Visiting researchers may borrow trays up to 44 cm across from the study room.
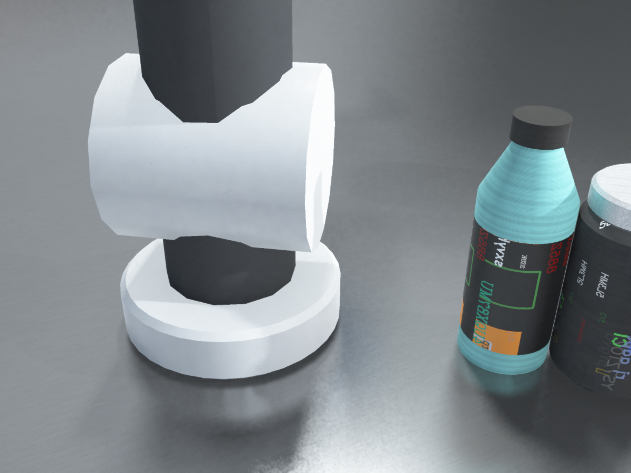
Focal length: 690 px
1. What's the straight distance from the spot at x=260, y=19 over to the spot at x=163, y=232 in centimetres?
about 13.1cm
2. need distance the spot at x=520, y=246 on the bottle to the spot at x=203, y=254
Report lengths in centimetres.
about 17.5cm
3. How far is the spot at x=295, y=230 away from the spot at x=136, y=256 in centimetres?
about 14.2cm
